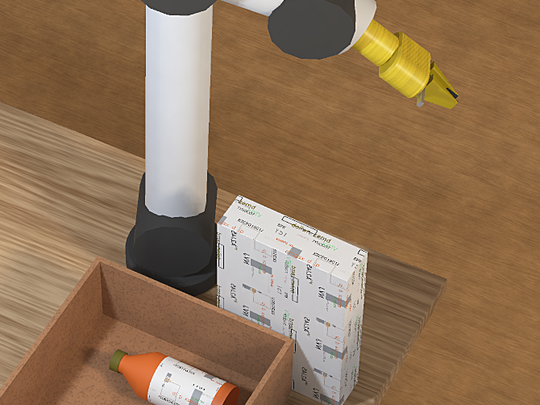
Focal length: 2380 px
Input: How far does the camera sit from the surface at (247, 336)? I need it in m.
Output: around 3.18 m
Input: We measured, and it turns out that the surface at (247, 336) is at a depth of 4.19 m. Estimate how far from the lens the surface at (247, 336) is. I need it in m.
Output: 4.19 m
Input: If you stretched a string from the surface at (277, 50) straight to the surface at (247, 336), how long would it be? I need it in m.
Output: around 2.44 m
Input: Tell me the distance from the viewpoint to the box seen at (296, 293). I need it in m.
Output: around 4.06 m
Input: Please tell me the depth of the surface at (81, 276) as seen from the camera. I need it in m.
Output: around 4.43 m
